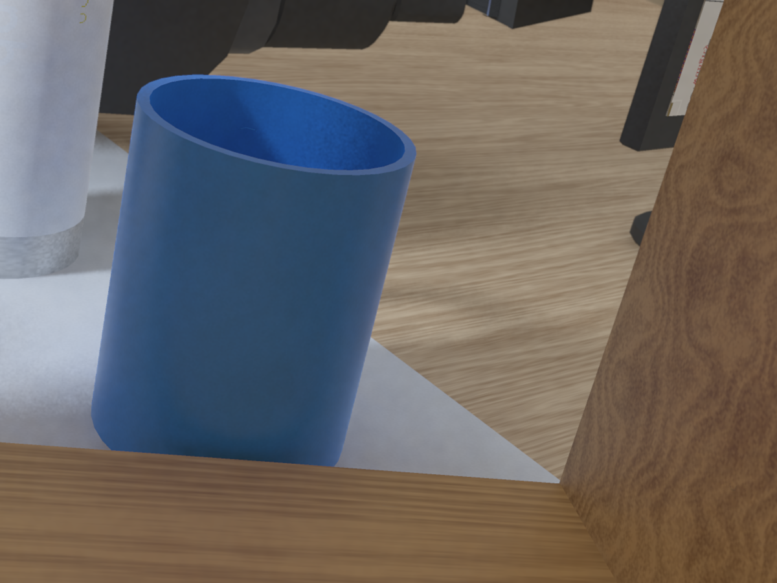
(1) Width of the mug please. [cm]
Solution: 6.9 cm
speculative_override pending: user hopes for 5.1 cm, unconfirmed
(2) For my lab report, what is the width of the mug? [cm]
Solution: 6.9 cm
